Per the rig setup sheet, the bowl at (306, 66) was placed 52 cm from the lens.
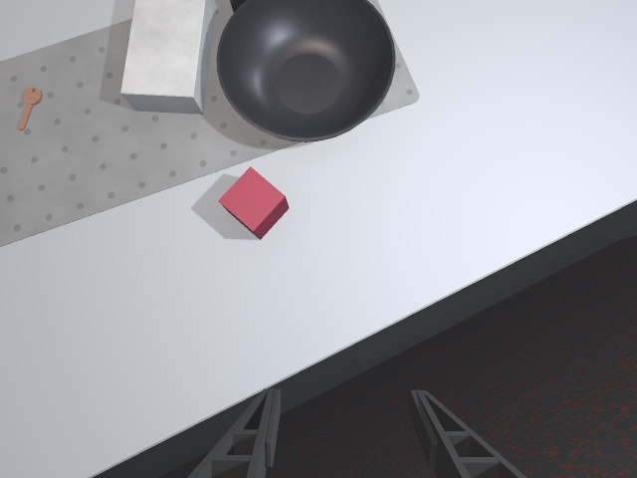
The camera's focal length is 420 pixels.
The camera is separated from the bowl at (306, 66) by 52 cm.
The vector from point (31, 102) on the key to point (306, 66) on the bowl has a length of 33.8 cm.
